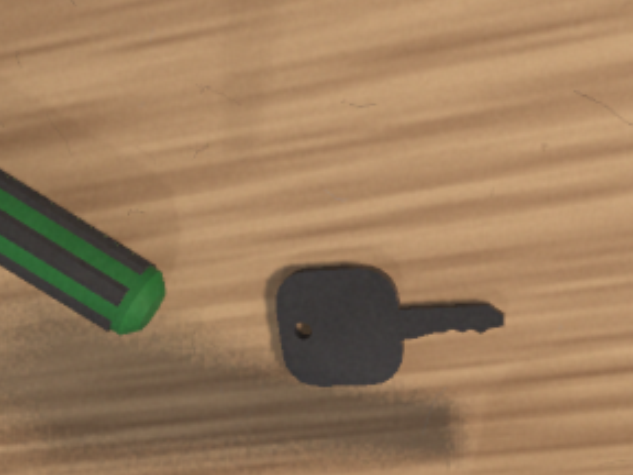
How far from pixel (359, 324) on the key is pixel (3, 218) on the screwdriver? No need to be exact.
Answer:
Approximately 0.08 m.
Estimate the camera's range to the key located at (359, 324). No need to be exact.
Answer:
I'd say 0.18 m.
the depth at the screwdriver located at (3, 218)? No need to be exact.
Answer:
I'd estimate 0.18 m.
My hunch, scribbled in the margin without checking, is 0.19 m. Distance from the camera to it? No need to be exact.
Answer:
0.18 m, roughly.
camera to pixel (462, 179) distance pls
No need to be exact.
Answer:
Looks like 0.17 m.
